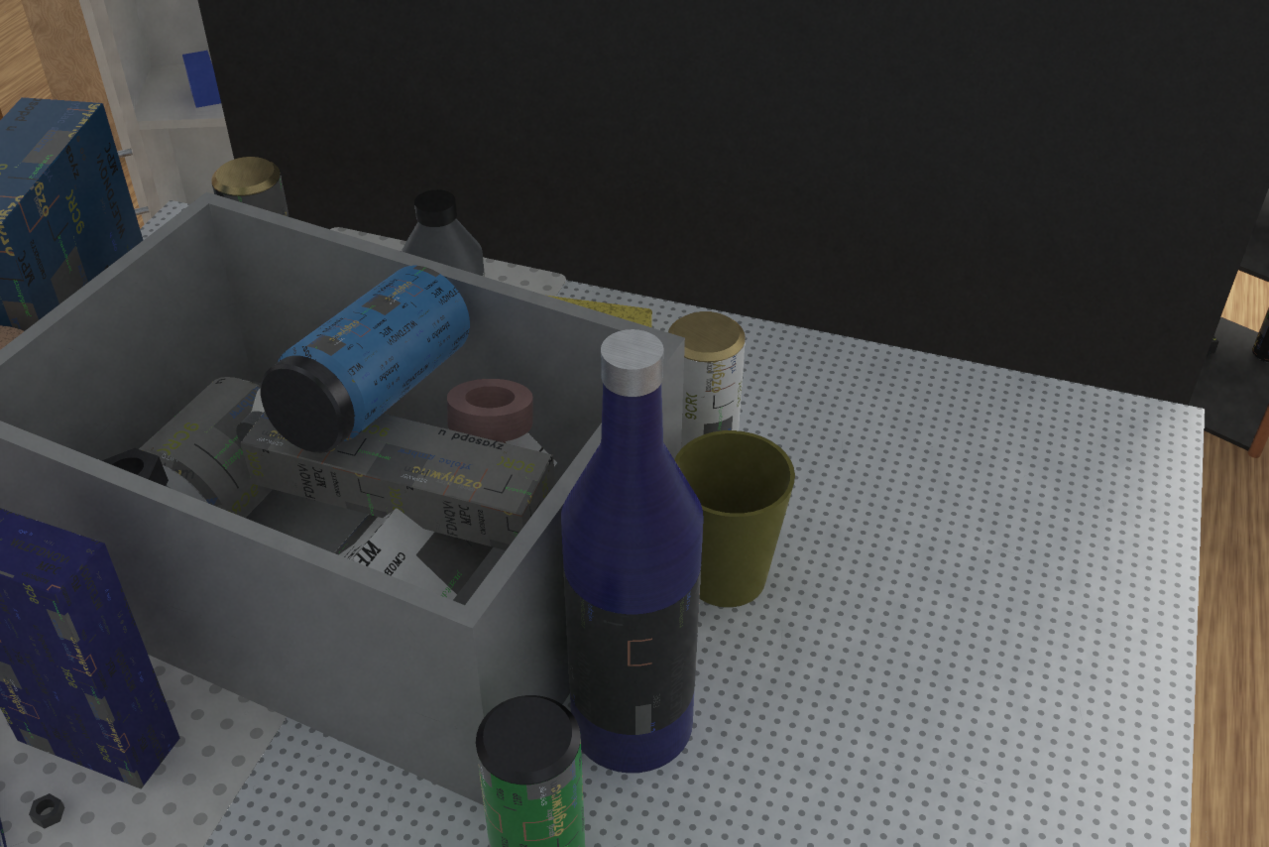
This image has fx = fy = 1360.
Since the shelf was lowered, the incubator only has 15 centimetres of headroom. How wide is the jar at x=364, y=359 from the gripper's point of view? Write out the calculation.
Distance from the camera ≈ 83.4 cm
Edge pixels: (334, 317), (397, 400)
Span in the image = √((397 - 334)² + (400 - 317)²) = 104 px
Actual span = distance from the camera × span in the image / focal length = 83.4 × 104 / 1360 = 6.4 cm
